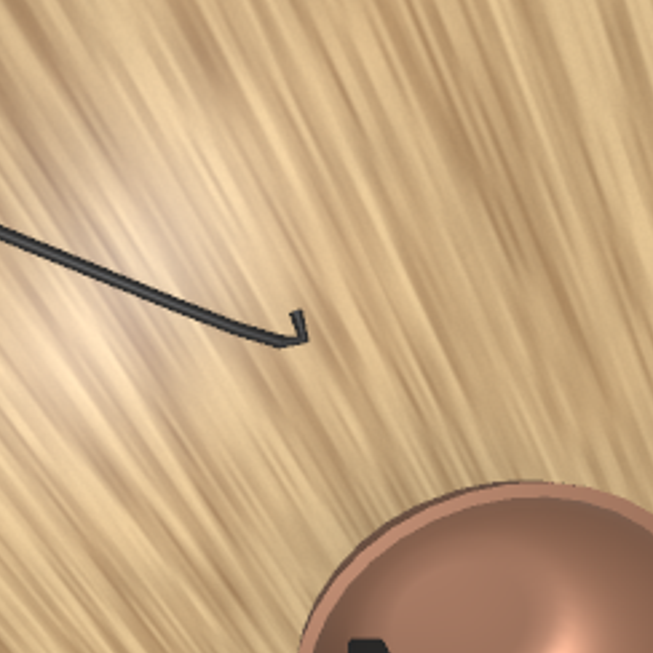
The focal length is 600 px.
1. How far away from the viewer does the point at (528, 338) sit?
14.9cm
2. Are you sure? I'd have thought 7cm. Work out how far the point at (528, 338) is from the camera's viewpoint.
14.9cm
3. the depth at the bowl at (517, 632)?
15.1cm
